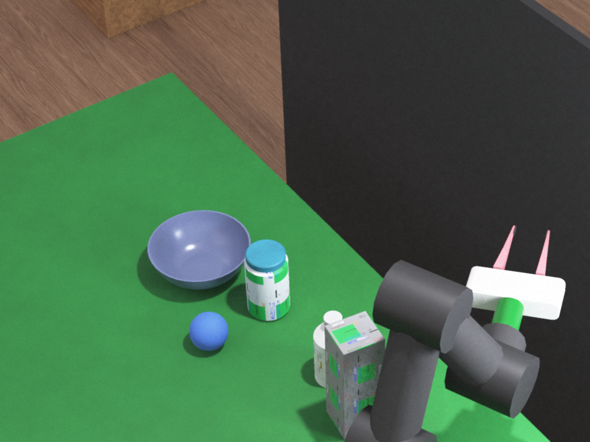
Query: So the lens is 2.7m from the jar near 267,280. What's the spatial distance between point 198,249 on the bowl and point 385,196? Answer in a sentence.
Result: I get 0.66m.
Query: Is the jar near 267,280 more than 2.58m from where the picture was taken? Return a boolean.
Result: true
